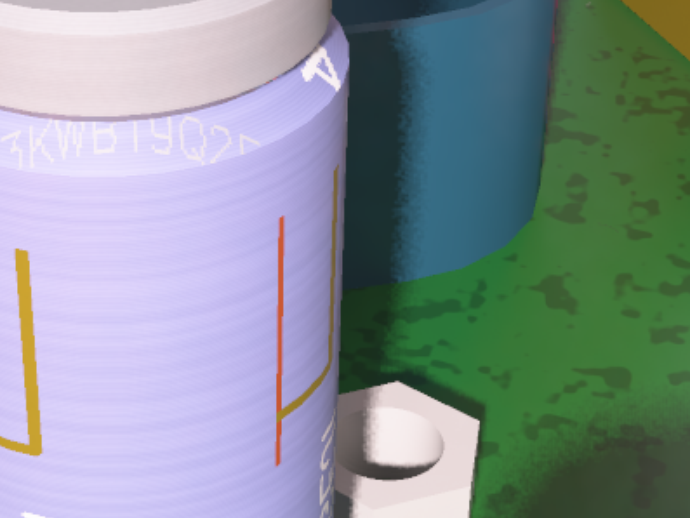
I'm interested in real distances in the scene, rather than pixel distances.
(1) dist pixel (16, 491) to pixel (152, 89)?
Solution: 6.6 cm
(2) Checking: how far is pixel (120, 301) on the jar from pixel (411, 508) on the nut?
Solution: 11.5 cm
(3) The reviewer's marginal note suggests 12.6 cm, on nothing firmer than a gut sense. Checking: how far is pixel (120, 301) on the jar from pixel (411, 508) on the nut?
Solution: 11.5 cm
